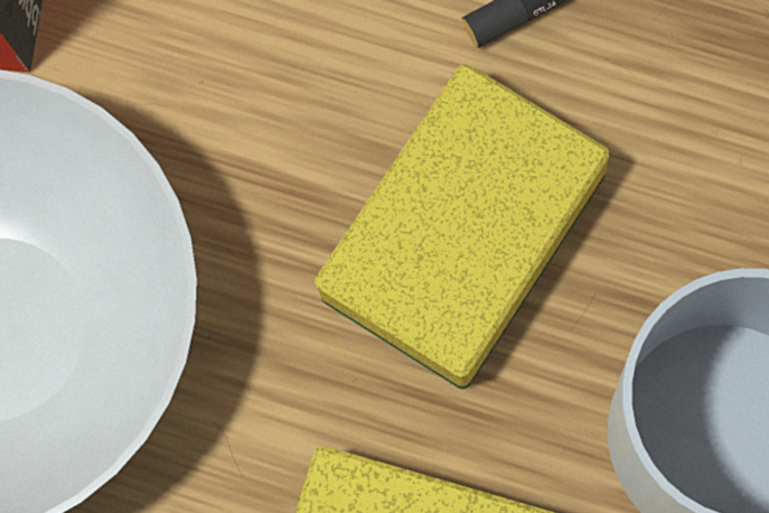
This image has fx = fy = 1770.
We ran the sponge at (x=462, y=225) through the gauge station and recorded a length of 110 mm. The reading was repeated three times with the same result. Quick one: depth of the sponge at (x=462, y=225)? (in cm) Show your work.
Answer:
Real size ≈ 11.0 cm (your figure)
Edges: (386, 342), (538, 107)
Apparent size = sqrt((538 - 386)^2 + (342 - 107)^2) = 280 px
Depth = focal length * real size / apparent size = 1770 * 11.0 / 280 = 69.5 cm
